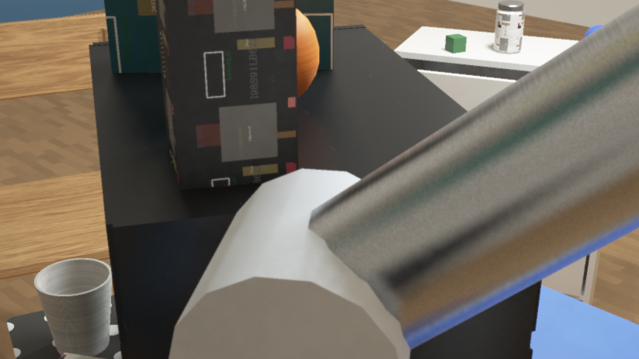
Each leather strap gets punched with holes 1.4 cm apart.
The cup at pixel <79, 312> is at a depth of 93.9 cm.
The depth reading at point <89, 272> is 100.1 cm.
